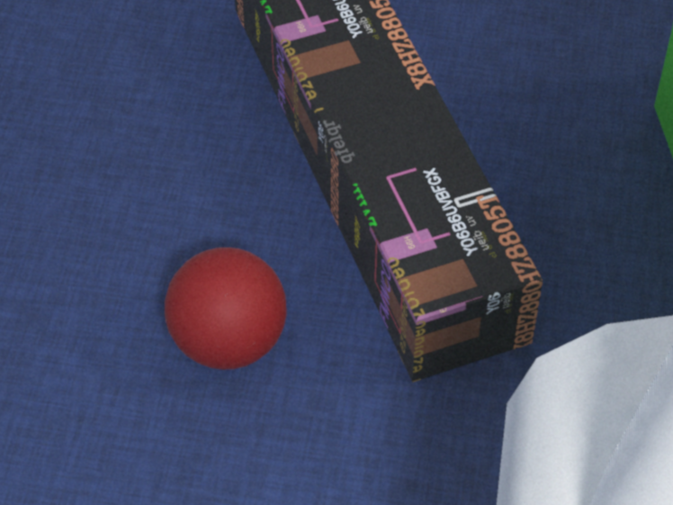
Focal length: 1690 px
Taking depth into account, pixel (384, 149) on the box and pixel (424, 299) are 62 millimeters apart.
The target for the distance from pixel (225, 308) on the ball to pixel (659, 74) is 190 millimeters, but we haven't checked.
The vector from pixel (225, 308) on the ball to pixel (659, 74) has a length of 208 millimeters.
